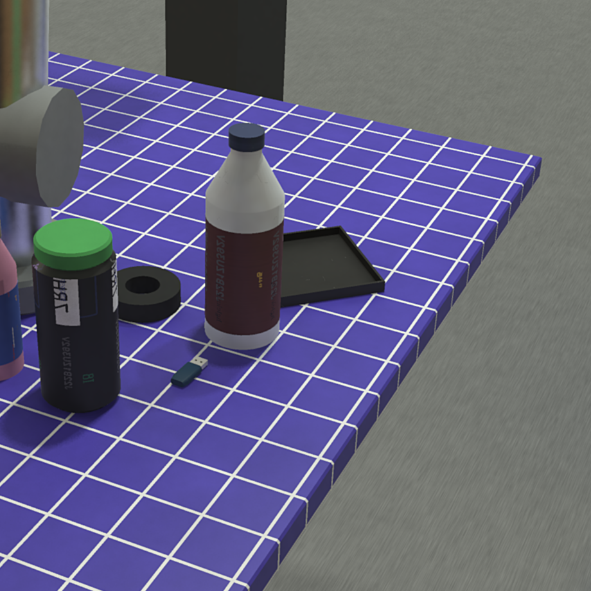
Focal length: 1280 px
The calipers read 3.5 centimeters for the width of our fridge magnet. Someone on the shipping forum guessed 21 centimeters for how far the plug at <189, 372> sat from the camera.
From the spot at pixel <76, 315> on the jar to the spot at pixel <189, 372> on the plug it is 13.5 centimeters.
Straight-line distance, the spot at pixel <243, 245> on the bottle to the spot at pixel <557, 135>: 290.6 centimeters.
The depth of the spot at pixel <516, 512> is 235.3 centimeters.
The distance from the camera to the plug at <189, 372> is 107.5 centimeters.
